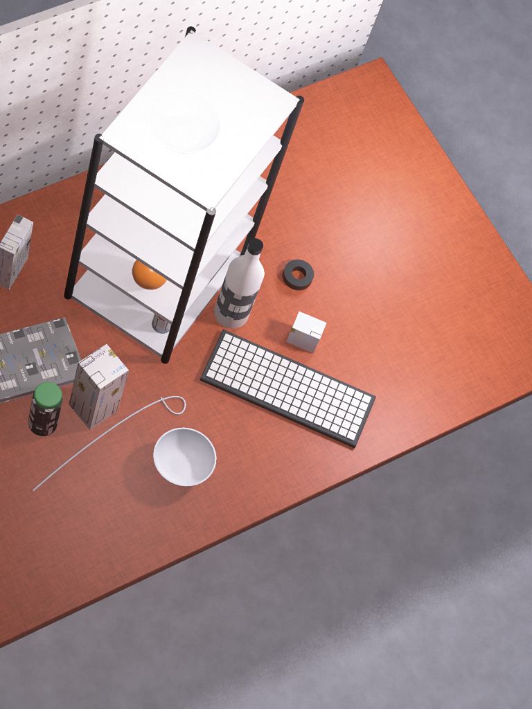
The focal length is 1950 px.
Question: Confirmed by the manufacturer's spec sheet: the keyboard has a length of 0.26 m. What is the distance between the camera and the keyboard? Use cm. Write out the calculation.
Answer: Actual size = 26.0 cm (your figure)
Opposite edges: (211, 354), (365, 422)
Apparent size = √((365 - 211)² + (422 - 354)²) = 168 px
Distance = focal length · actual size / apparent size = 1950 · 26.0 / 168 = 301.8 cm
